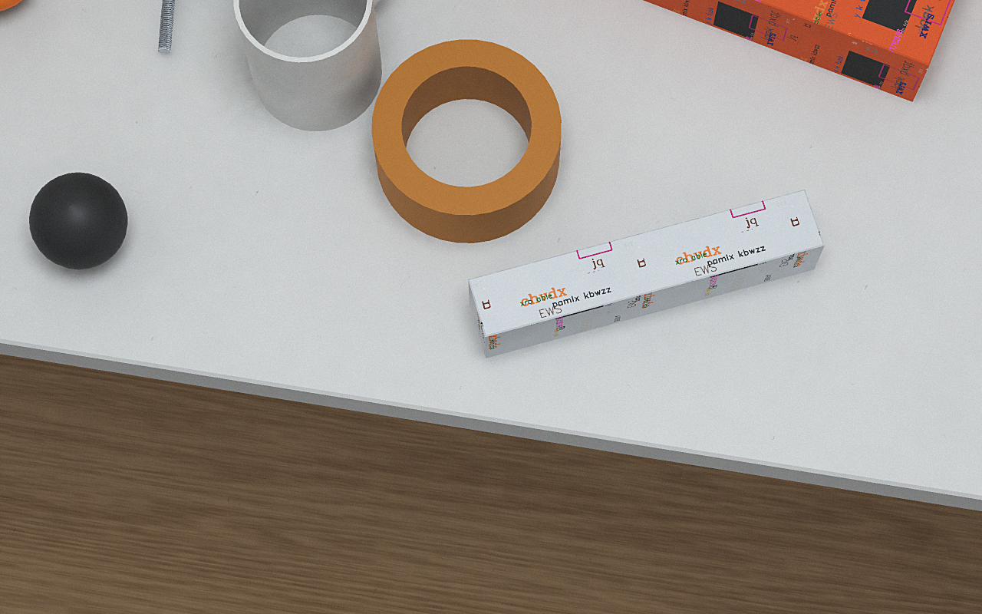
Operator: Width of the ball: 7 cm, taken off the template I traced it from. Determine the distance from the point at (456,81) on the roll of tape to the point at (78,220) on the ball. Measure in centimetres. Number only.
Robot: 30
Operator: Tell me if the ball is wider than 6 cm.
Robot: Yes.
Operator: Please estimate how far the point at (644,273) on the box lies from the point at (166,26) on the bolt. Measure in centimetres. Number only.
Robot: 42
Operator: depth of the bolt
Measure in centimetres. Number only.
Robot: 163
